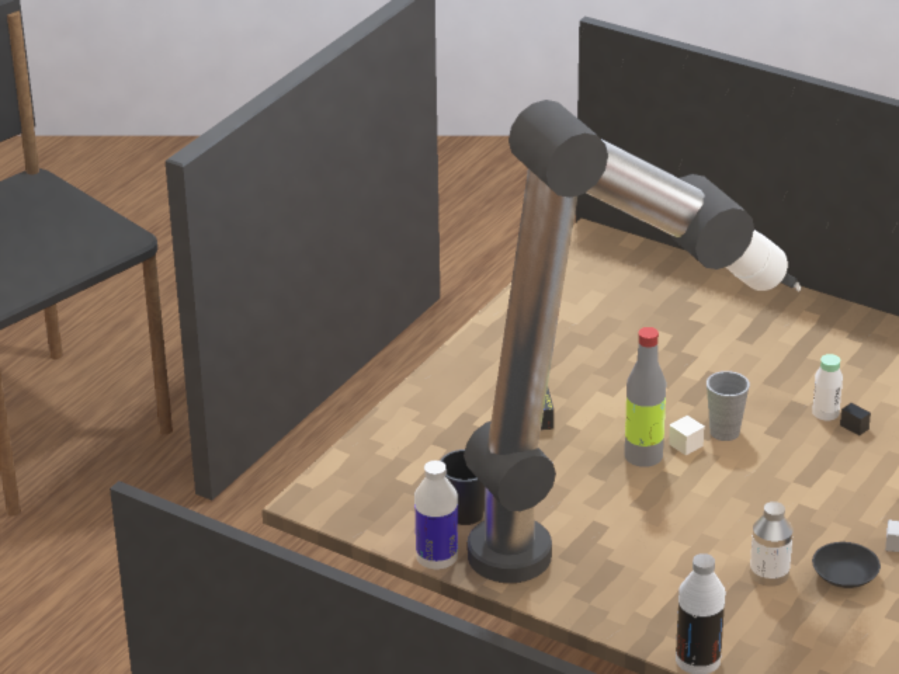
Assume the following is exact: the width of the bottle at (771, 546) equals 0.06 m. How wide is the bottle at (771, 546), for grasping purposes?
0.06 m

